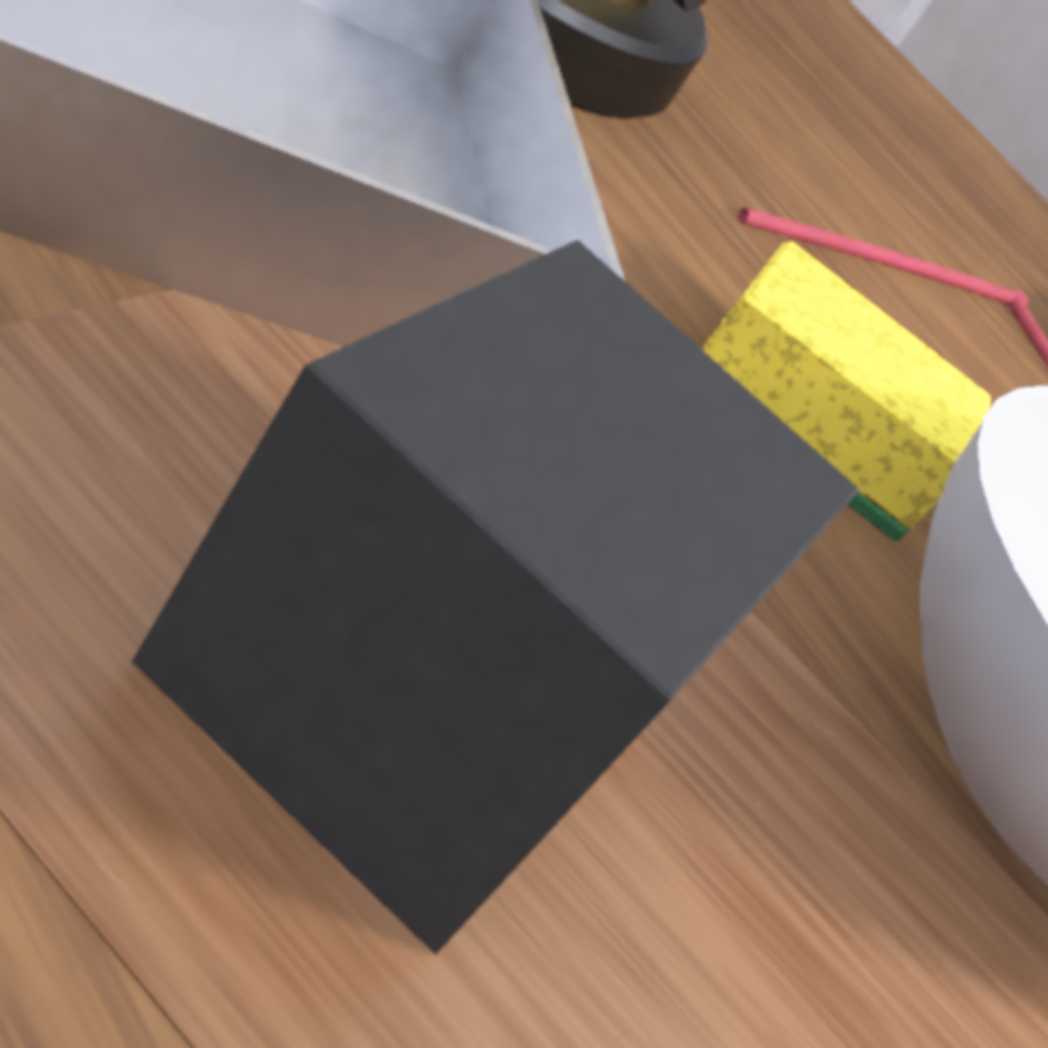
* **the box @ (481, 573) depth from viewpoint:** 26.7 cm.
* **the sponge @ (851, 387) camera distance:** 49.9 cm.
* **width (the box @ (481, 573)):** 8.3 cm.
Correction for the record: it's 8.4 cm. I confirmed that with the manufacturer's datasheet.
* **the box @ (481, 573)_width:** 8.4 cm.
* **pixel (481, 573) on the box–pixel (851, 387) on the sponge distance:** 26.2 cm.
